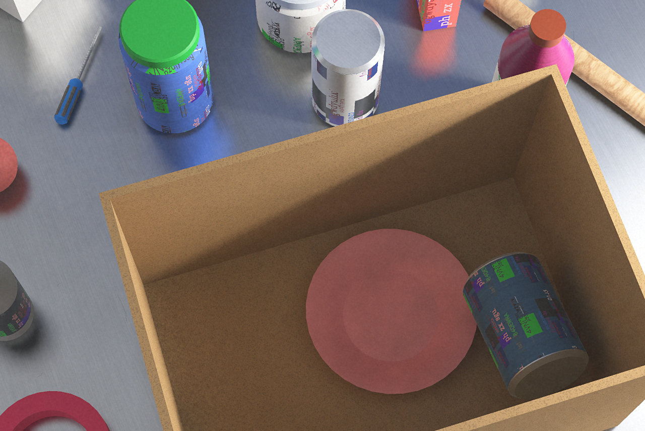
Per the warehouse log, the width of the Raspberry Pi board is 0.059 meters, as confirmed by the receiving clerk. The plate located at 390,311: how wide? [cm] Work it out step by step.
Distance from the camera ~ 120.0 cm
Endpoints: (307, 325), (464, 299)
Apparent size = sqrt((464 - 307)**2 + (325 - 299)**2) = 159 px
Focal length ~ 1320 px
Actual size = distance from the camera * apparent size / focal length = 120.0 * 159 / 1320 = 14.5 cm
